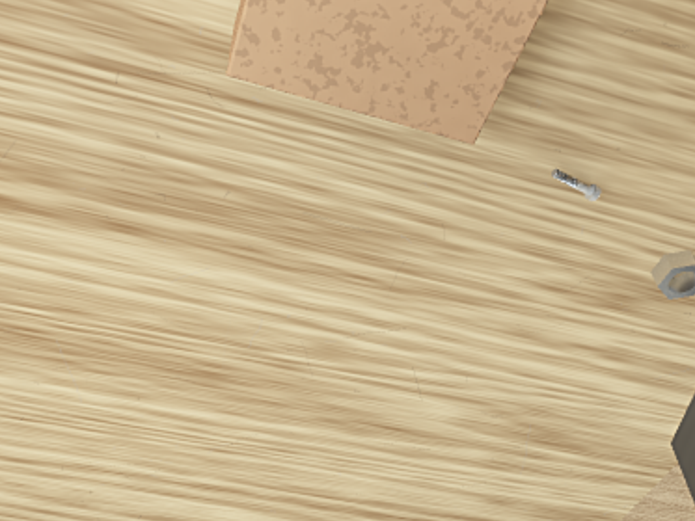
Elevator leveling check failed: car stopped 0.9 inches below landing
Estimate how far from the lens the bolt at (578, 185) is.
roughly 10.5 inches

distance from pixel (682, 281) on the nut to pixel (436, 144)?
roughly 4.6 inches

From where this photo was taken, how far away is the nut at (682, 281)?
roughly 11.8 inches

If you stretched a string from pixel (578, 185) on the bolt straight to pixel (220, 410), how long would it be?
roughly 7.1 inches

